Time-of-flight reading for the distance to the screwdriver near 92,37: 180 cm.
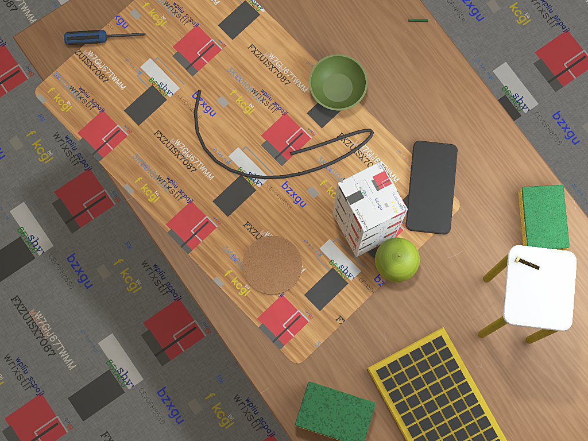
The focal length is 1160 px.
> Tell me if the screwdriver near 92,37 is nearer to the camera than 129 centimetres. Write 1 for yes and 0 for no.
0
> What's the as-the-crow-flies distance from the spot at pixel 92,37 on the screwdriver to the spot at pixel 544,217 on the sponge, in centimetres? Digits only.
75
